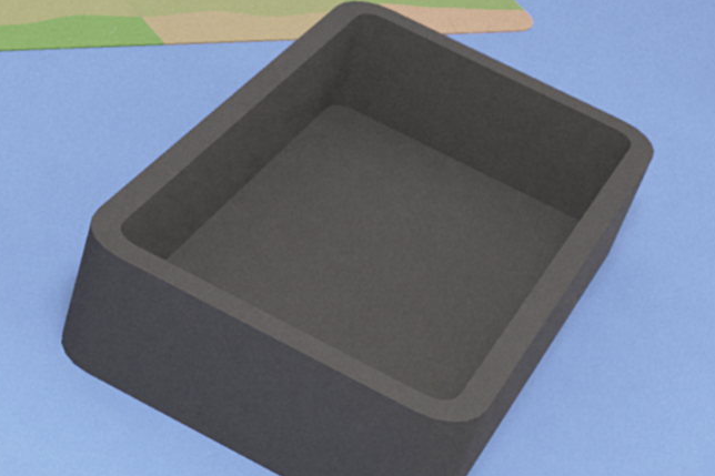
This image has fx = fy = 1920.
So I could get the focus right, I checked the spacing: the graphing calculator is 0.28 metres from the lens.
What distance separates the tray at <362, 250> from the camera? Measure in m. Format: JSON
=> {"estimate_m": 0.572}
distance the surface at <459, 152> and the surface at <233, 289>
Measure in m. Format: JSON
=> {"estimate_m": 0.12}
